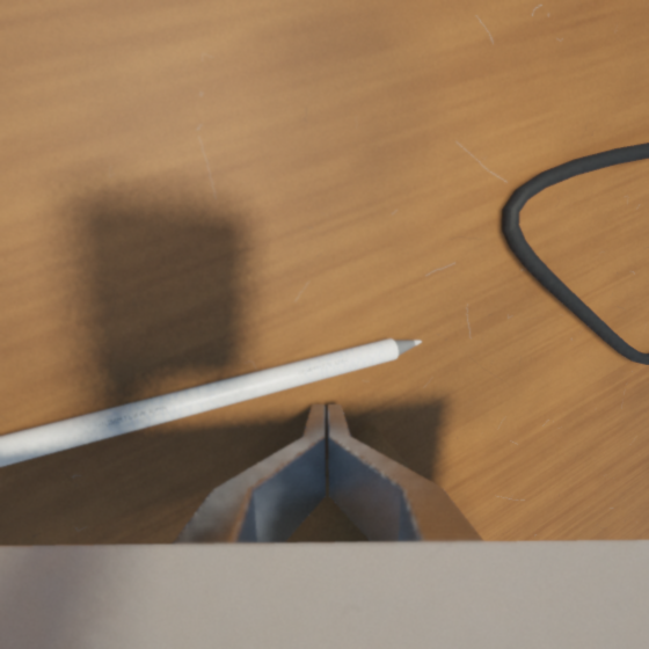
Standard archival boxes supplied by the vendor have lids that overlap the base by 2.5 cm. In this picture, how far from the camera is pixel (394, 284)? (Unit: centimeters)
11.6 cm
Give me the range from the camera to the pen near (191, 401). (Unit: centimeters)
9.6 cm
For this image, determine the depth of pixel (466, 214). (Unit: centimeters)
11.7 cm
